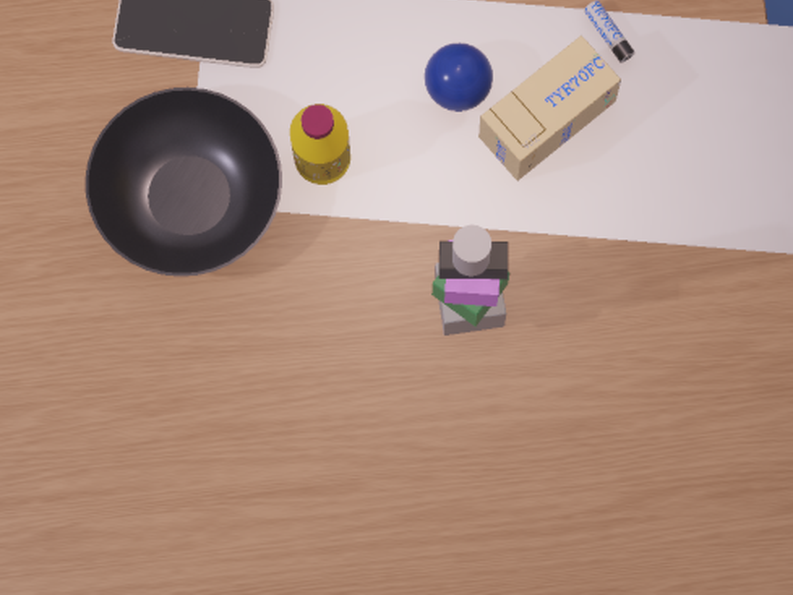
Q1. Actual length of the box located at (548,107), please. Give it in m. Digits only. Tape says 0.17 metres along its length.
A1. 0.17

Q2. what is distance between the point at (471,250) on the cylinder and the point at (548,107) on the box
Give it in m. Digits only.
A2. 0.33

